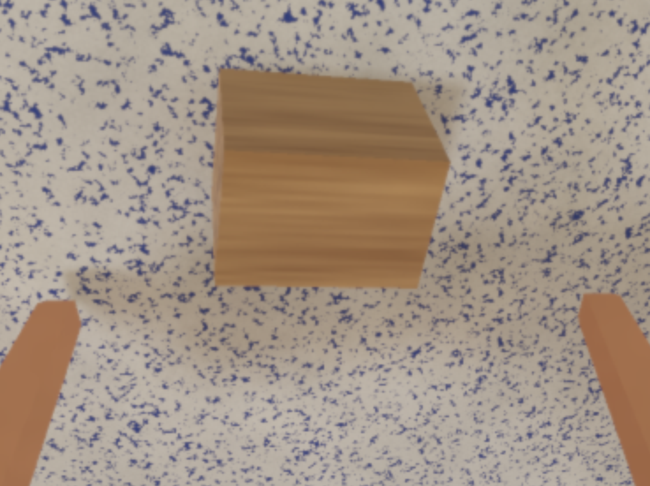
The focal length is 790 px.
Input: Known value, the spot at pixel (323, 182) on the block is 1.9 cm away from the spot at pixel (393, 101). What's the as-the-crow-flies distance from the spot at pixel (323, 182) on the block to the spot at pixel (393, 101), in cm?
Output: 1.9
